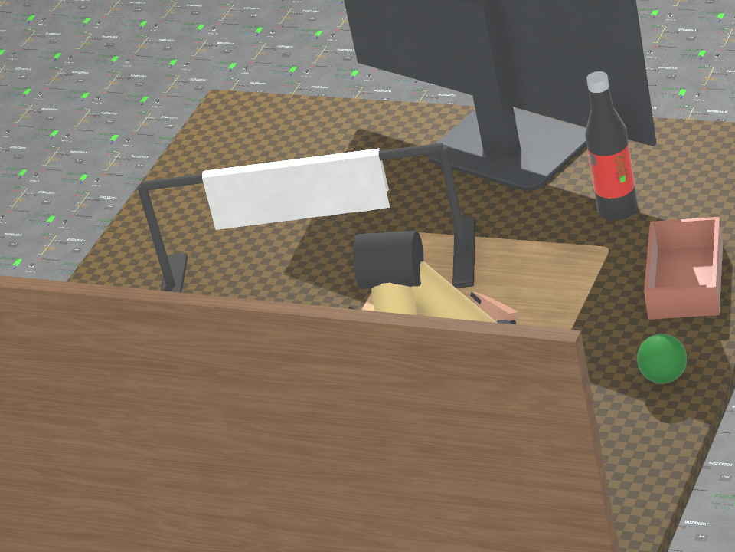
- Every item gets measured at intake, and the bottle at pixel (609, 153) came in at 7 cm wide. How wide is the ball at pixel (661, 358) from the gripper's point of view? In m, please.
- roughly 0.08 m
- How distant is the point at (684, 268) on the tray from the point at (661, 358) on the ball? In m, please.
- roughly 0.32 m
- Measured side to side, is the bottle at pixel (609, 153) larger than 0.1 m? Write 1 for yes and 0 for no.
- 0
